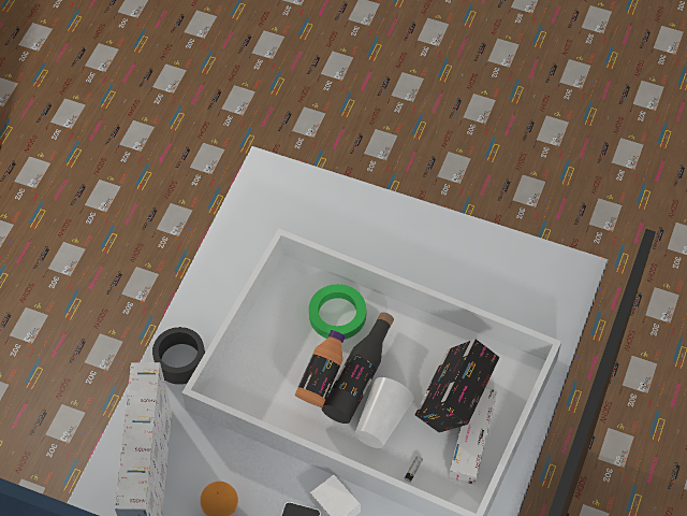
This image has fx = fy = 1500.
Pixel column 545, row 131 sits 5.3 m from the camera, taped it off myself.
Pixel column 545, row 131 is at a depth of 5.3 m.
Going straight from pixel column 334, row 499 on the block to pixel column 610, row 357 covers 0.7 m.
